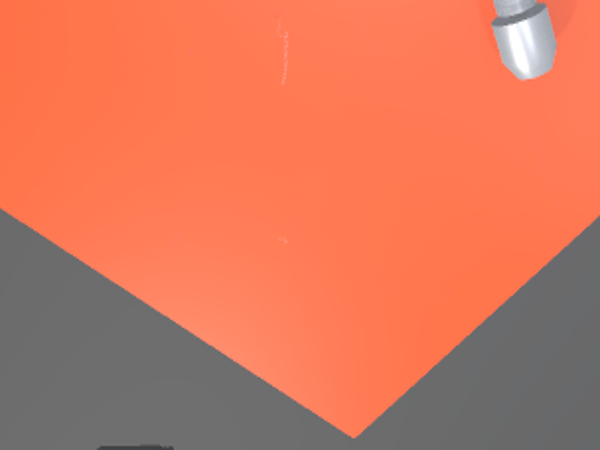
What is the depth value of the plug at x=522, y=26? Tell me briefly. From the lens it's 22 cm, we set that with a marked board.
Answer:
Based on your figure, 22 cm.
